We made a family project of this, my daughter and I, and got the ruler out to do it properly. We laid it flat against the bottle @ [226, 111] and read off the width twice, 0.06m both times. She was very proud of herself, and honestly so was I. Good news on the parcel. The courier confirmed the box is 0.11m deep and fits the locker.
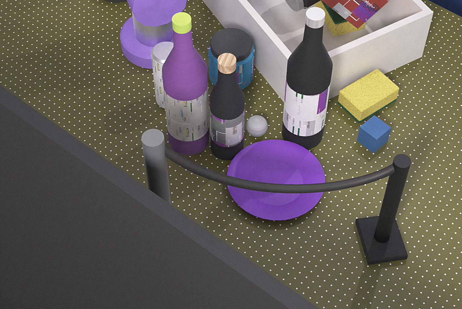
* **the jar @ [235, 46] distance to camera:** 1.62m.
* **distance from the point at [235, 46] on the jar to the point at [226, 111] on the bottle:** 0.2m.
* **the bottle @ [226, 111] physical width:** 0.06m.
